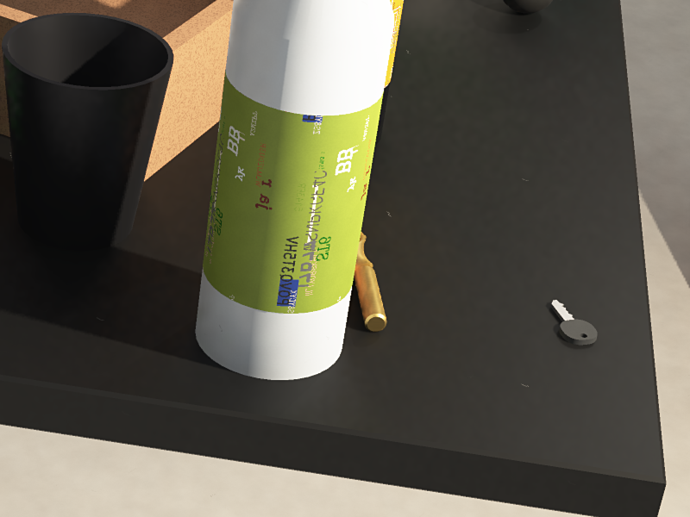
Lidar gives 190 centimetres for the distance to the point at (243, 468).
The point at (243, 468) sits 190 centimetres from the camera.
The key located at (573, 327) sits 89 centimetres from the camera.
